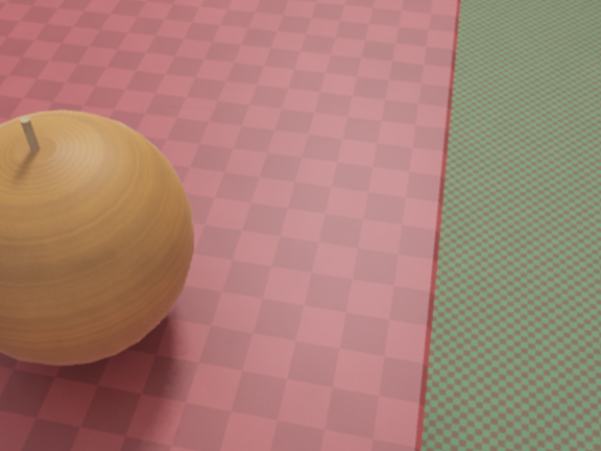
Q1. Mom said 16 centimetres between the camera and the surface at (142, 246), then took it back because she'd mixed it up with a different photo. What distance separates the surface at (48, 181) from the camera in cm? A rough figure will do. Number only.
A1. 18

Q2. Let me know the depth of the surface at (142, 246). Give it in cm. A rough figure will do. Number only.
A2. 19

